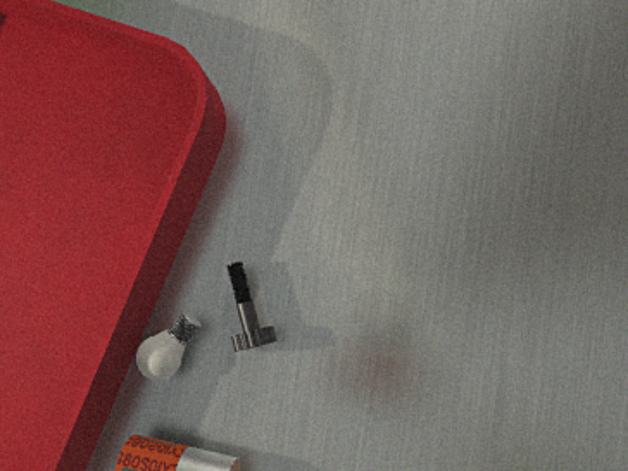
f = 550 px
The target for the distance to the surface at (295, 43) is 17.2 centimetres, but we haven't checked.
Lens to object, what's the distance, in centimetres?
Looks like 33.5 centimetres.
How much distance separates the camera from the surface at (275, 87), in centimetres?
Depth: 33.3 centimetres.
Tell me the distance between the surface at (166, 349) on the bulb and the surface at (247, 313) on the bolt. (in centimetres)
I'd say 4.9 centimetres.
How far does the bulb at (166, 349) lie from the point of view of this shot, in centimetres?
29.1 centimetres, roughly.
